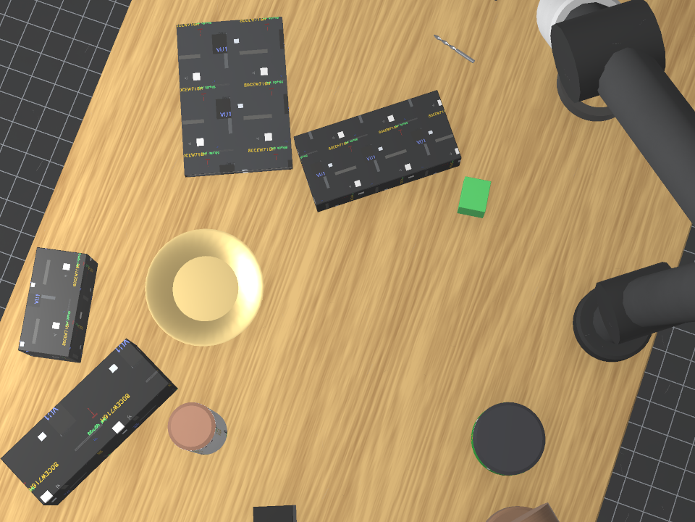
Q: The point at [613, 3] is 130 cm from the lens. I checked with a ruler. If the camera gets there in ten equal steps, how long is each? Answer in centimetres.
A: 13 cm
